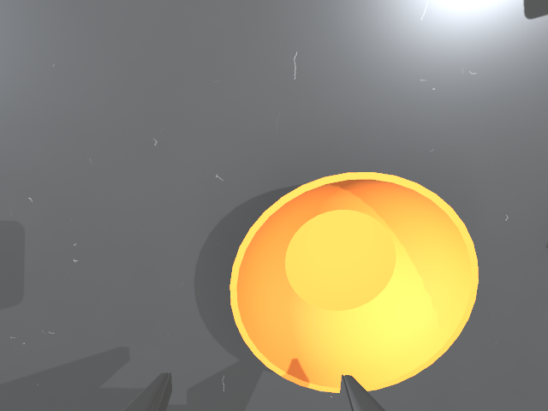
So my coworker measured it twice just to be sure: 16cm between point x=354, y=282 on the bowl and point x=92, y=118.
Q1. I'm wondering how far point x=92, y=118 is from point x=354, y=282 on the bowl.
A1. 16cm

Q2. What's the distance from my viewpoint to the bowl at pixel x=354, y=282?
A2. 20.8cm

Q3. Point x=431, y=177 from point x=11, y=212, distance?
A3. 22cm

